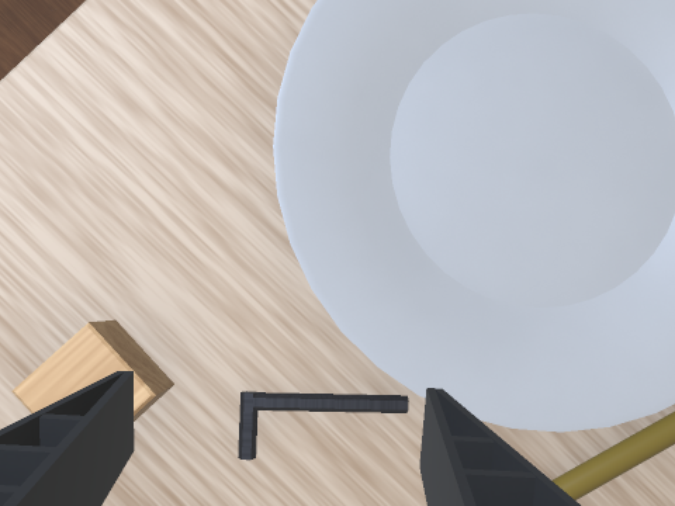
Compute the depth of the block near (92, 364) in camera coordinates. 22.4 cm.
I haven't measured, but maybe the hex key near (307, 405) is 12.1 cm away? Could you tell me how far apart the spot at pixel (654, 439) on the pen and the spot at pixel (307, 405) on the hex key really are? 13.1 cm.
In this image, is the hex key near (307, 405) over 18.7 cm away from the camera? Yes.
